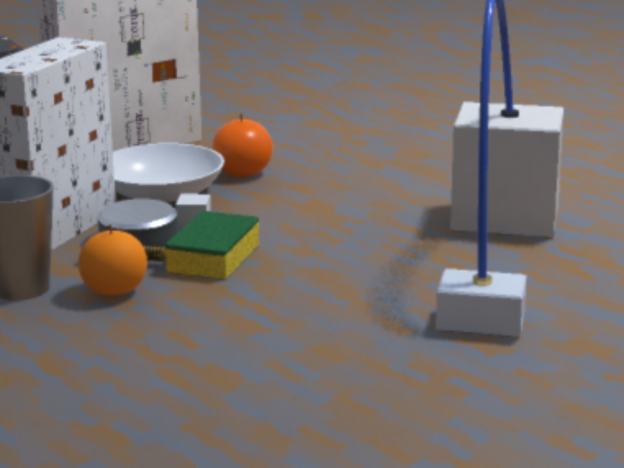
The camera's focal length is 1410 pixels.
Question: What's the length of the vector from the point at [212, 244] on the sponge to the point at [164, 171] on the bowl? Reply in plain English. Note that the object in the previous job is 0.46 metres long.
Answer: The distance is about 0.31 metres.

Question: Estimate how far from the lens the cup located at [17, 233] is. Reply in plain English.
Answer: Approximately 1.35 metres.

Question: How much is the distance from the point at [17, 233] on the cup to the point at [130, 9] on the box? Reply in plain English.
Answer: I'd say 0.48 metres.

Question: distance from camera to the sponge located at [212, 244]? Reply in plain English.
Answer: 1.43 metres, roughly.

